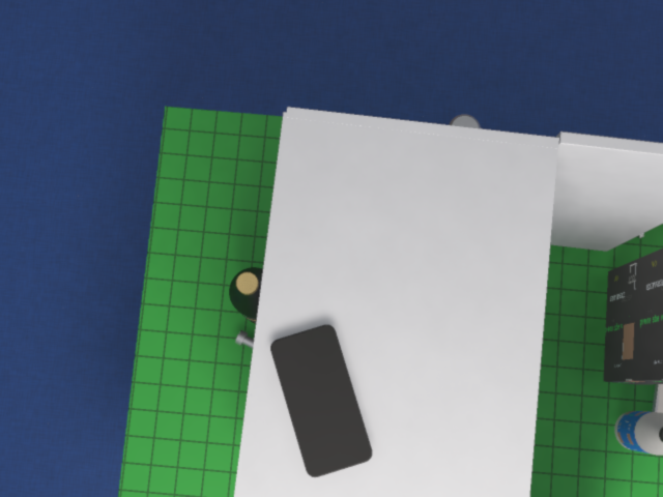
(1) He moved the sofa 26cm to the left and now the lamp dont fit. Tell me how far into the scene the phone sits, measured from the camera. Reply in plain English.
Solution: About 96.1cm from the camera.
